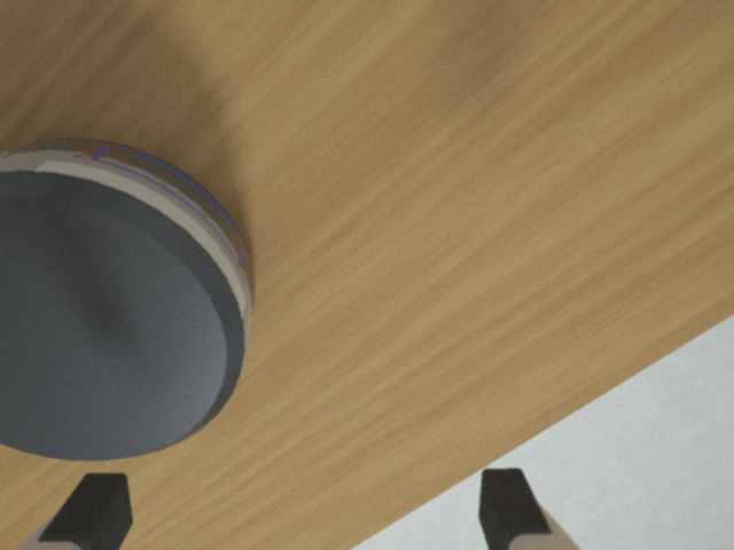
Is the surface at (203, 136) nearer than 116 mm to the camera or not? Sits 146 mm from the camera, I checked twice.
No

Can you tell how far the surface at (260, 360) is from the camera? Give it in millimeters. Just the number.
183

